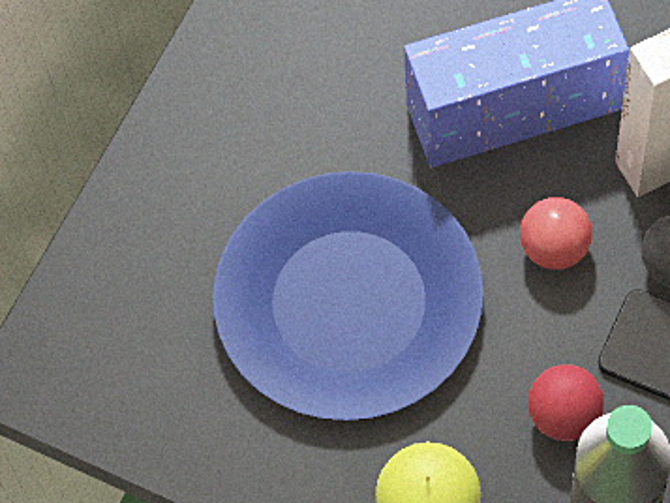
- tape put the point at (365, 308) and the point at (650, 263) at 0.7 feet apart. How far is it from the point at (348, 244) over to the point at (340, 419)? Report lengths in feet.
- It comes to 0.5 feet.
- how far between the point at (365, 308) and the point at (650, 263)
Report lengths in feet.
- Straight line: 0.7 feet.
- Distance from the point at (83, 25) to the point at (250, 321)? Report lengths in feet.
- It comes to 1.2 feet.
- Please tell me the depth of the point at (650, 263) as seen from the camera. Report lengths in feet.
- The camera is 5.6 feet from the point at (650, 263).
